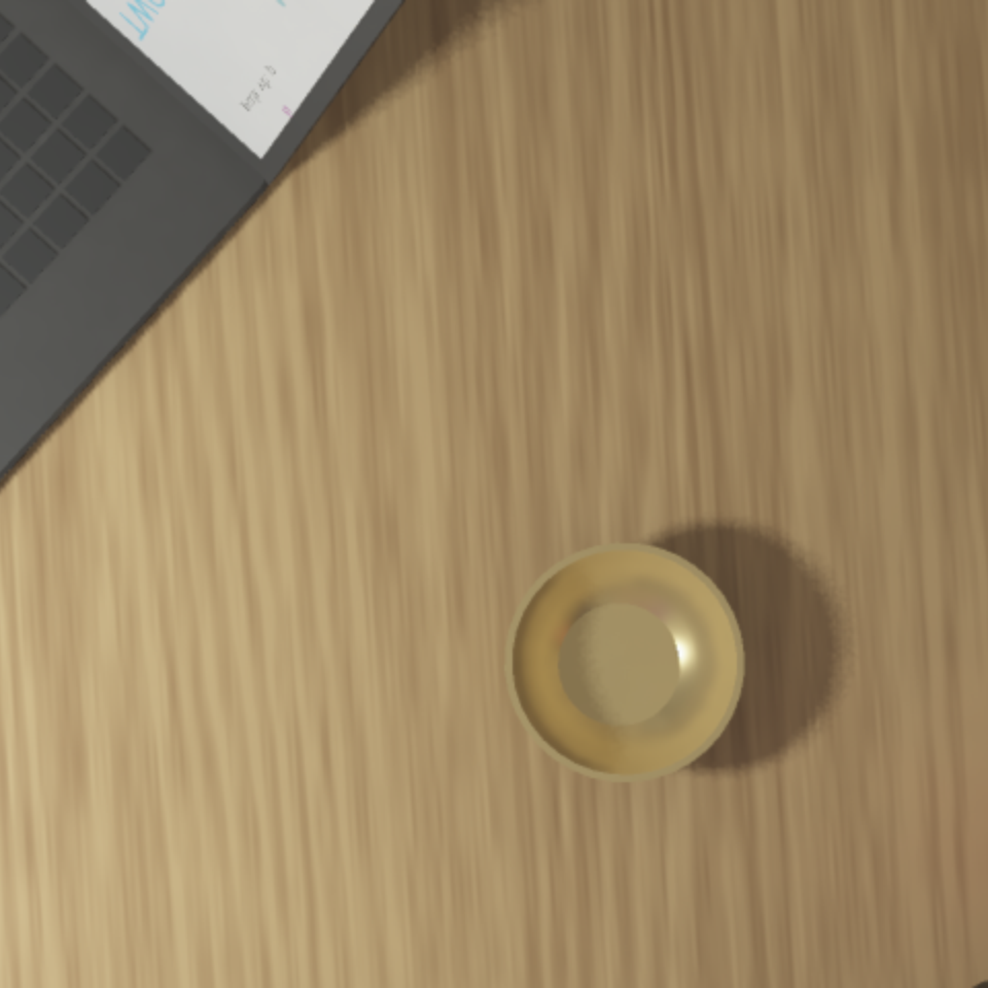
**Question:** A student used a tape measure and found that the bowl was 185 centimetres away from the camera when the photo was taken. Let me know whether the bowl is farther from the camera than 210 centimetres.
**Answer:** no

